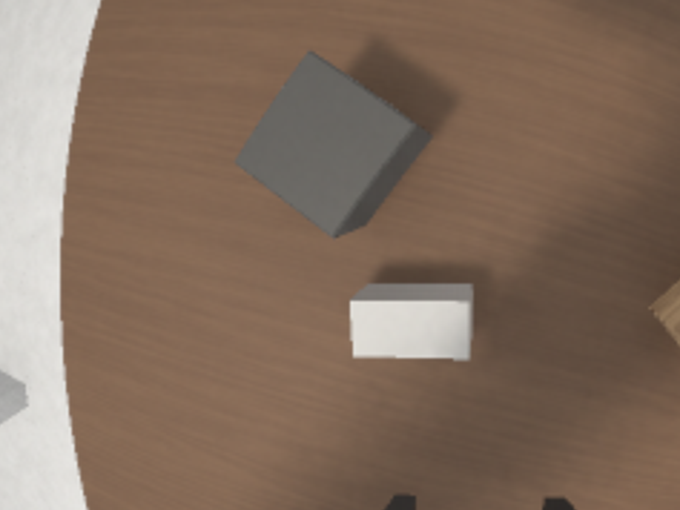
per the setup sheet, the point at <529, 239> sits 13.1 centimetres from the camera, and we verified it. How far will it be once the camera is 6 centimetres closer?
7.1 centimetres

